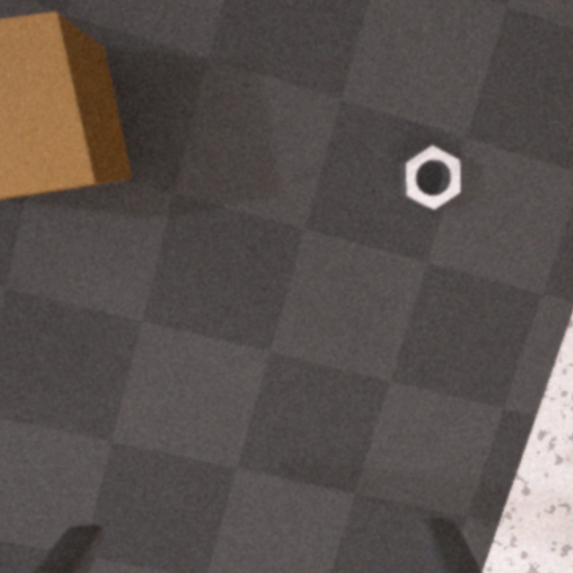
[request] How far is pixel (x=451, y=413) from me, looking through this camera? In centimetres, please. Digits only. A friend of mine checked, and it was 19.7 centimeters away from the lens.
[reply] 19.7
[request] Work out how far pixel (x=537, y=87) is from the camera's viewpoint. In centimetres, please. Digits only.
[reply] 17.4
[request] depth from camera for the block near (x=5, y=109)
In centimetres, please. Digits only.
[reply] 13.3
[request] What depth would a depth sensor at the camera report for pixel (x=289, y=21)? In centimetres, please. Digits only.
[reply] 16.8
